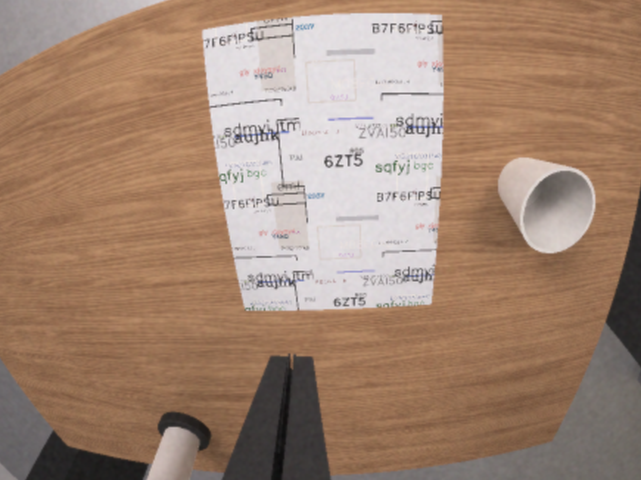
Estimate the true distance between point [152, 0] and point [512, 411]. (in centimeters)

127.2

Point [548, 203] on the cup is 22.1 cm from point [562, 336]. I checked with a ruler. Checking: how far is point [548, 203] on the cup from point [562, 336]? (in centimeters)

22.1

